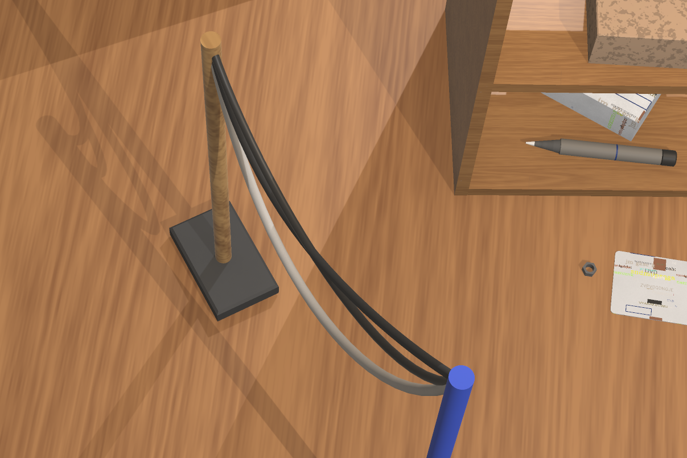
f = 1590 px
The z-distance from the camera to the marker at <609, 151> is 49 inches.
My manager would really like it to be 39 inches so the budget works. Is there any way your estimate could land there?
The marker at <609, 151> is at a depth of 49 inches.
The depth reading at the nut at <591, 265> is 48 inches.
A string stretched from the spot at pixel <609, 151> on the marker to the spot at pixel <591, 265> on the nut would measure 4 inches.
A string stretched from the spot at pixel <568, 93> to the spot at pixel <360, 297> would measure 17 inches.
